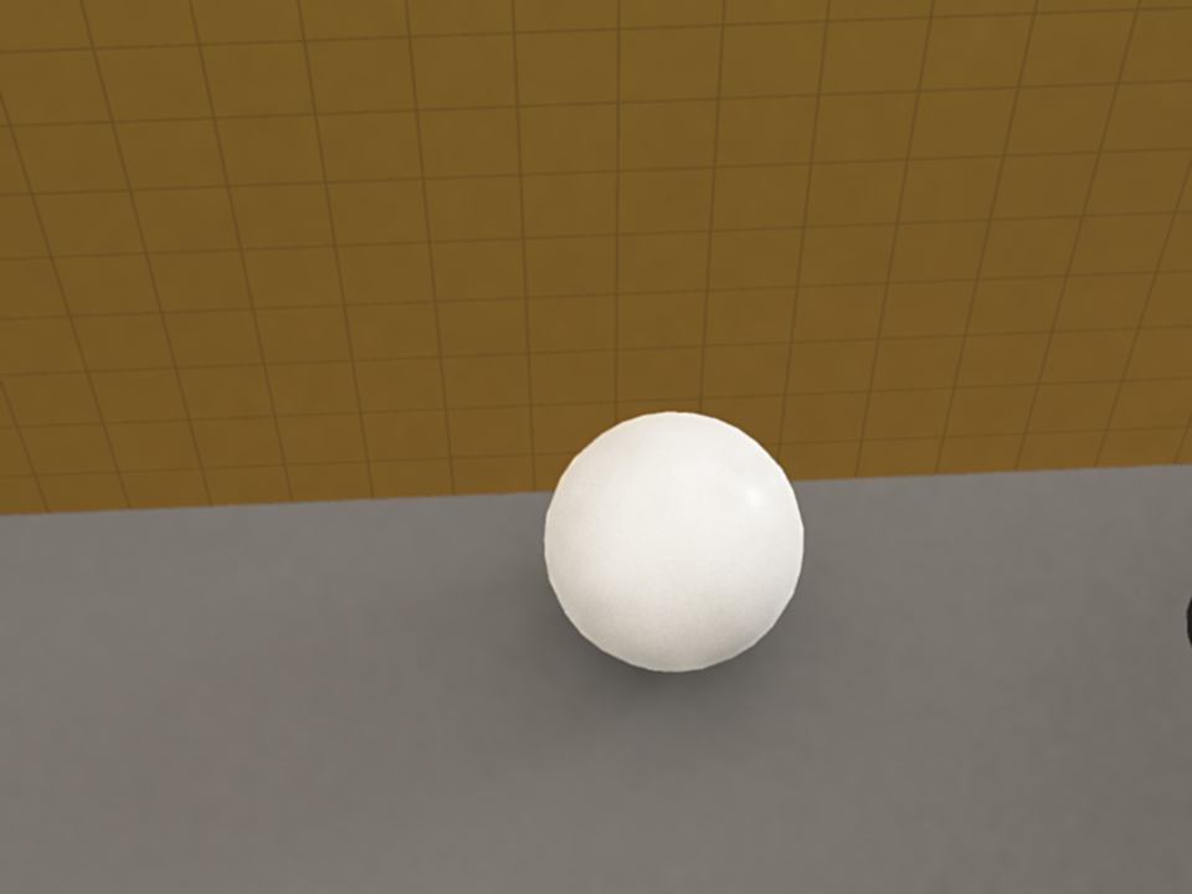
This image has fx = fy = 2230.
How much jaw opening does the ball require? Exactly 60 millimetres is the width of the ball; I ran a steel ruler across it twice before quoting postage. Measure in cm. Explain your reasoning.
Physical size = 6.0 cm (from the question)
There's nothing to calculate: the width is 6.0 cm.
